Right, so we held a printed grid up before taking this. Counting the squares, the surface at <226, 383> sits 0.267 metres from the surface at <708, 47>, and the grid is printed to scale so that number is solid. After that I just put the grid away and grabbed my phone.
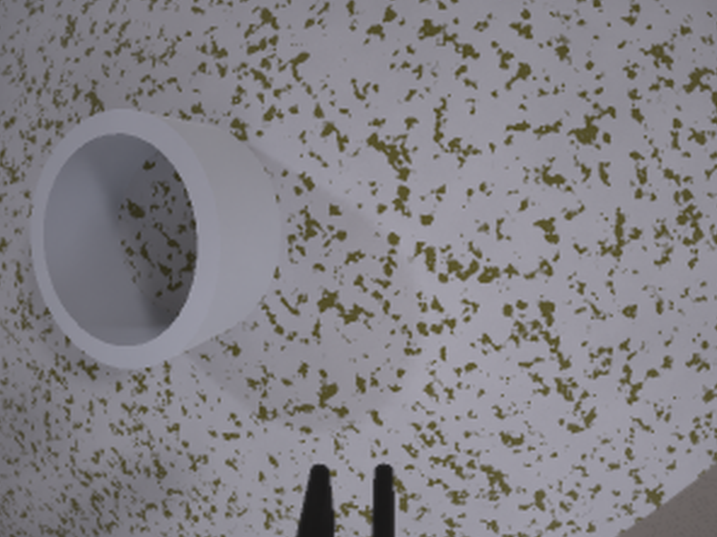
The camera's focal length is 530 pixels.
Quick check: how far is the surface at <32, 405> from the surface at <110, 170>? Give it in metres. I get 0.178 metres.
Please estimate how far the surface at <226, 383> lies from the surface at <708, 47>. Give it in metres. It's 0.267 metres.
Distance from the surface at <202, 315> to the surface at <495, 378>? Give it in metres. I get 0.121 metres.
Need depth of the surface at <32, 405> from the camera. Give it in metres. It's 0.293 metres away.
